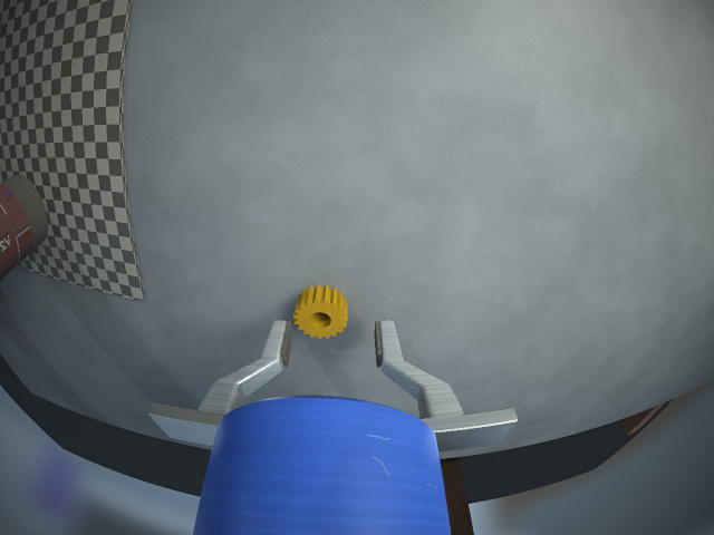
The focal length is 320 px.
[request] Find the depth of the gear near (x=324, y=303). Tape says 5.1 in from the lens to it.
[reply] 5.1 in.
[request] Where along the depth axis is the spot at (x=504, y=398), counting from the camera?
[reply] The depth is 7.8 in.
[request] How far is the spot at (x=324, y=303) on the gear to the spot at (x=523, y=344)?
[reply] It comes to 4.8 in.
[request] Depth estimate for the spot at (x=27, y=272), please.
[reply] It's 5.1 in away.
